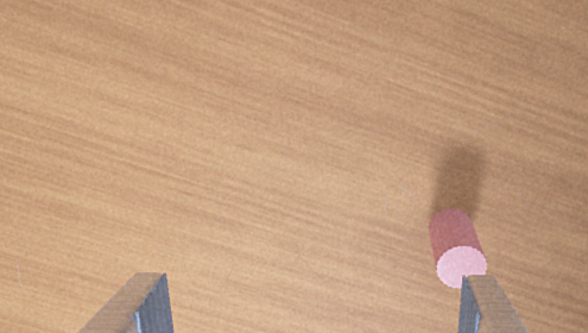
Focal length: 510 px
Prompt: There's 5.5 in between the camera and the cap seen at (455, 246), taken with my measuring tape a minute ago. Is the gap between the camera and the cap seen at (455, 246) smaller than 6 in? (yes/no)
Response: Yes

